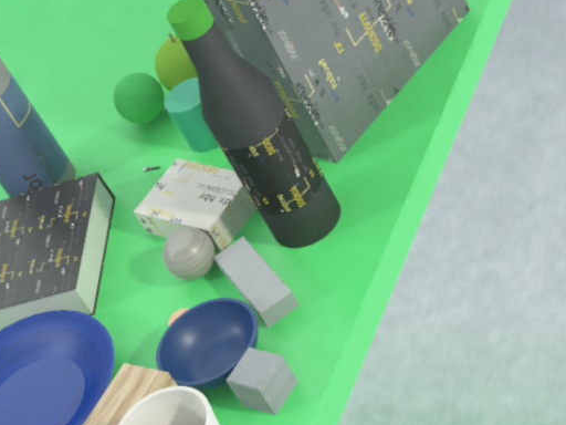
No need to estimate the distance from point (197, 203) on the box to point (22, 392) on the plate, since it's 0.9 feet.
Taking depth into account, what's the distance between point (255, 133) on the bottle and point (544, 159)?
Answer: I get 4.4 feet.
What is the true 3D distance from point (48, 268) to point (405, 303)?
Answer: Straight line: 3.6 feet.
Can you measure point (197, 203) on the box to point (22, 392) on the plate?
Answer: You said it's 0.9 feet.
